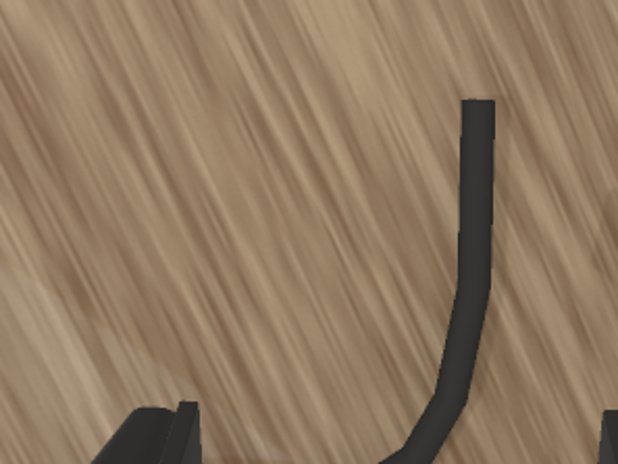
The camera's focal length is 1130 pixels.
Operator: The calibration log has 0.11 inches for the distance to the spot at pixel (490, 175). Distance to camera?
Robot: That 0.11 inches doesn't fit this picture. I'd estimate 8 inches.
